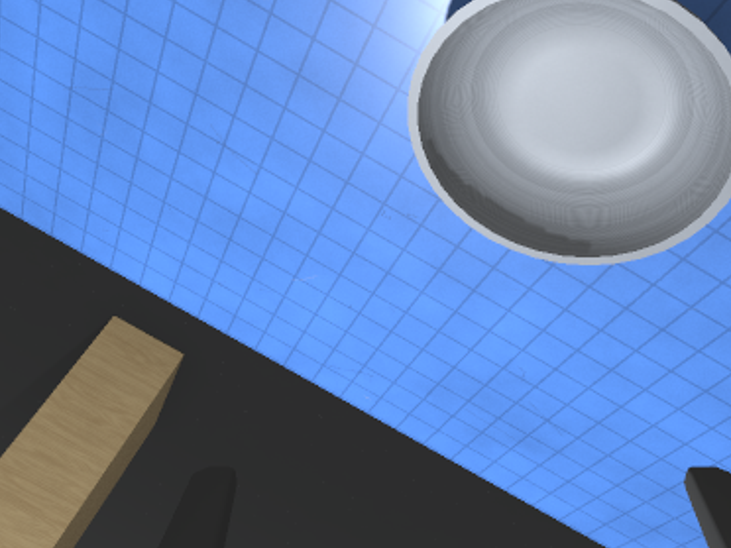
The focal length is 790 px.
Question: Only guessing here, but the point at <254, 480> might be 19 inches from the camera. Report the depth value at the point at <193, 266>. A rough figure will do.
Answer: 13 inches

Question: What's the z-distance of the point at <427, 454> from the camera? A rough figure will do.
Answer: 68 inches

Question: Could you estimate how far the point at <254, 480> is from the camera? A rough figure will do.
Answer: 82 inches

